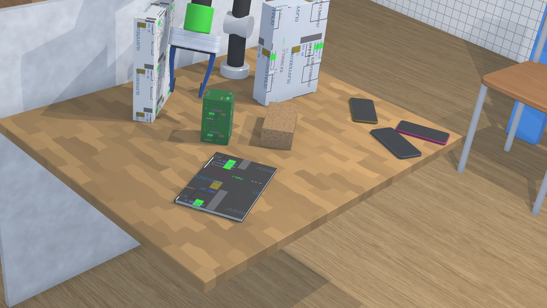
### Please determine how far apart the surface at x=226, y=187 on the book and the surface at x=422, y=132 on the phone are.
Looks like 0.65 m.

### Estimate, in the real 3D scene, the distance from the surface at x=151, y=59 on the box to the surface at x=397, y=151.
0.68 m or so.

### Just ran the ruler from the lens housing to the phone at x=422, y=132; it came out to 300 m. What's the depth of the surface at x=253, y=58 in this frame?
The depth is 2.29 m.

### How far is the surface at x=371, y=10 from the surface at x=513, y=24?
I'd say 1.04 m.

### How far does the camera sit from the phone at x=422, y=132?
300 m can't be right. It looks like about 1.94 m.

